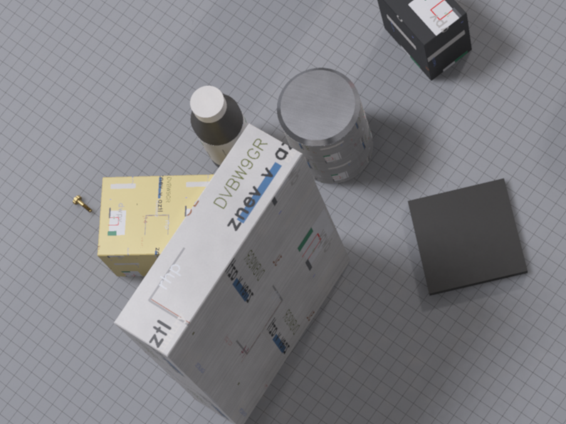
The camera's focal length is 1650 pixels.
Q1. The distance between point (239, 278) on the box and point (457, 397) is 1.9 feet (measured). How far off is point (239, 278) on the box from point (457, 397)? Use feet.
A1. 1.9 feet

